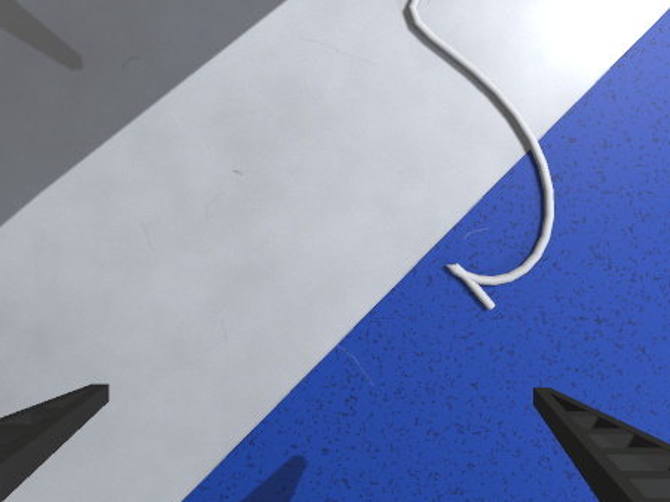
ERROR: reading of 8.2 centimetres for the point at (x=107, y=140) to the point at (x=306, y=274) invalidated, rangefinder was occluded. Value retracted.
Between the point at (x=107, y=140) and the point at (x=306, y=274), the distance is 9.7 centimetres.
